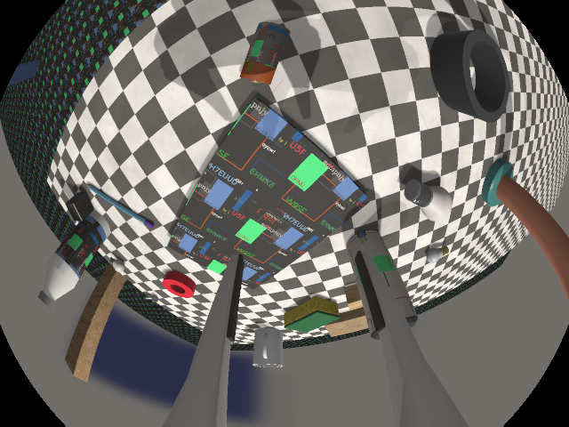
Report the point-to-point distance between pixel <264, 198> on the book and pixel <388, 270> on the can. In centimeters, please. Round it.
15

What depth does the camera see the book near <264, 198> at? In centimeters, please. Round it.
19

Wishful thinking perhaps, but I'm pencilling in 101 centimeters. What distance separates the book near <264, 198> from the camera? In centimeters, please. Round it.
19

